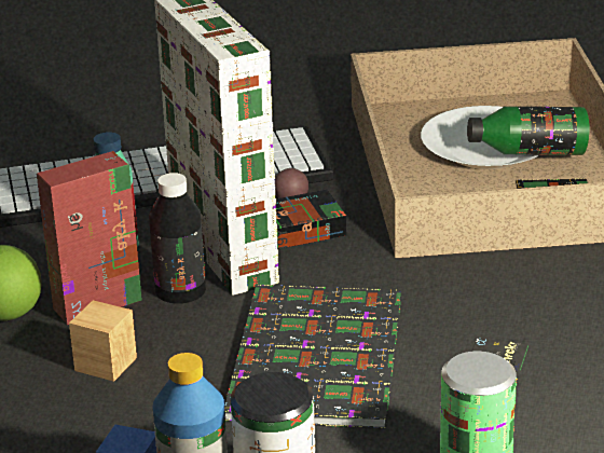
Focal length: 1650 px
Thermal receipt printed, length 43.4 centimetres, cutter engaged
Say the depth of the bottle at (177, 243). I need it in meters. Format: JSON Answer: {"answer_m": 1.77}
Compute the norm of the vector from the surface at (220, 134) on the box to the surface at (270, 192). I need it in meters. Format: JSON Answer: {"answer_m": 0.09}
